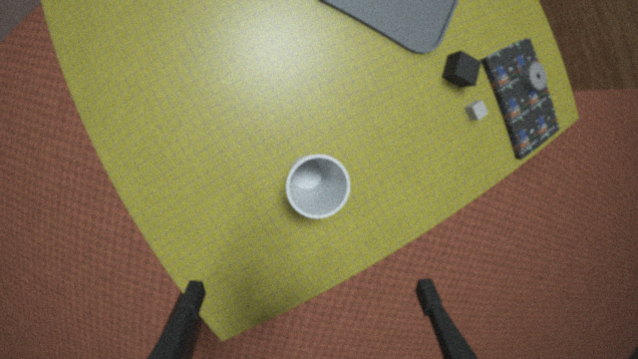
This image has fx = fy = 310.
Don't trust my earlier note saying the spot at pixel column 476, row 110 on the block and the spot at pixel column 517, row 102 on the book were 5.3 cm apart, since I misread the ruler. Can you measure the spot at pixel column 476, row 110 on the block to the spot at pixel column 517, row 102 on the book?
10.3 cm
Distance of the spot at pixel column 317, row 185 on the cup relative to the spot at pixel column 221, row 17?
26.6 cm
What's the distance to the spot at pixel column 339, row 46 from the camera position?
40.3 cm
